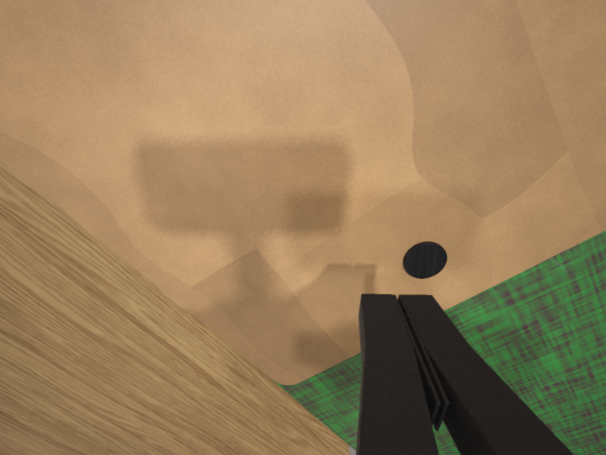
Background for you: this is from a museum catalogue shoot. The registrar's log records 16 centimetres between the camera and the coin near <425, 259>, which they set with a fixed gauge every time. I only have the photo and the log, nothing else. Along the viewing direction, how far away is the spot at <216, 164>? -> 13.9 centimetres
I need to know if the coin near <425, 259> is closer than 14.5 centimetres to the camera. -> no
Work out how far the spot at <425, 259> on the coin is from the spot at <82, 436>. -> 242.1 centimetres
